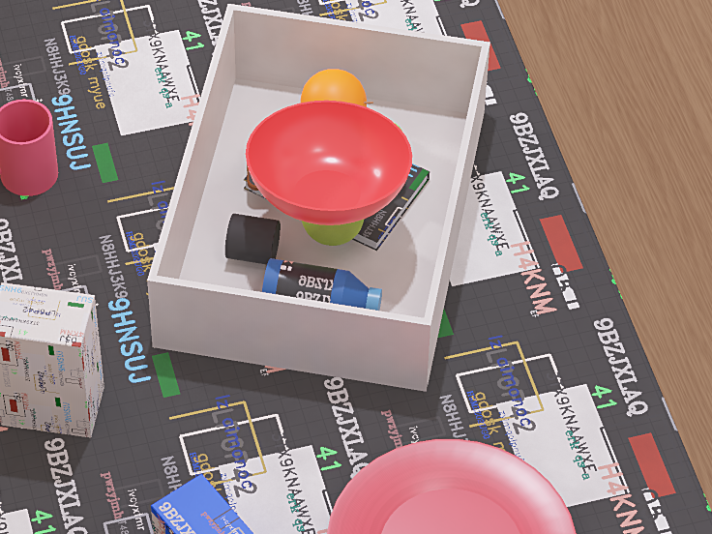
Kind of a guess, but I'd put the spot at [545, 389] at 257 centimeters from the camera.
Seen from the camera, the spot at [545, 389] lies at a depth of 286 centimeters.
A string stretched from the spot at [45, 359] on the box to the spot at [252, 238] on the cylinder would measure 31 centimeters.
